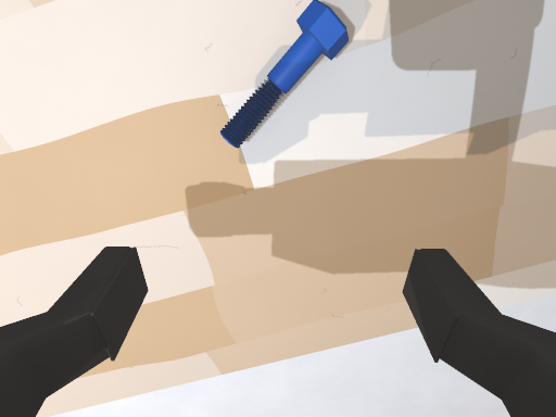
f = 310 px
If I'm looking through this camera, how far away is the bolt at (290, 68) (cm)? Around 11 cm
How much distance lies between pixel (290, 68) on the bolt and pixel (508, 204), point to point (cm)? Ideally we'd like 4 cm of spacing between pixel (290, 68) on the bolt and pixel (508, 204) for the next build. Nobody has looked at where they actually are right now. Around 13 cm
